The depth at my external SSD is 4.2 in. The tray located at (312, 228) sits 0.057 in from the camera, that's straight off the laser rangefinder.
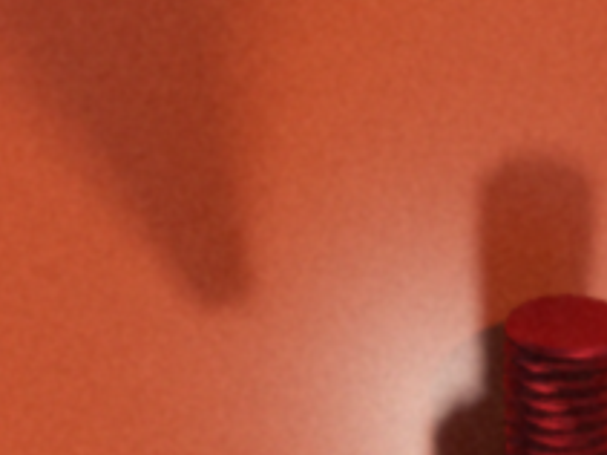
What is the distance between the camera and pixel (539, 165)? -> Approximately 4.9 in
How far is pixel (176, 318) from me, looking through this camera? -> Approximately 5.2 in
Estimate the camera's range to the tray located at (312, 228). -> I think there's been a mix-up: it looks like 5 in, not 0.057 in.
